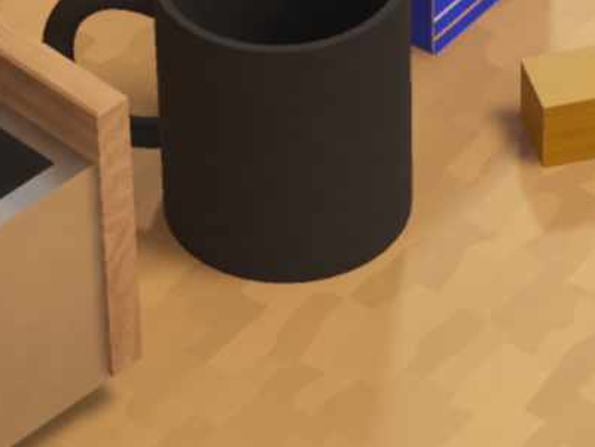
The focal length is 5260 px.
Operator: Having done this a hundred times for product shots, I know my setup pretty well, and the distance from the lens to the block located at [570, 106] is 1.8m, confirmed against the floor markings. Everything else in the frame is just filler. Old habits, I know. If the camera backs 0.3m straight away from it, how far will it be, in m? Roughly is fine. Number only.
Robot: 2.1
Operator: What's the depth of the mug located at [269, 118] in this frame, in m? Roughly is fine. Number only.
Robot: 1.7
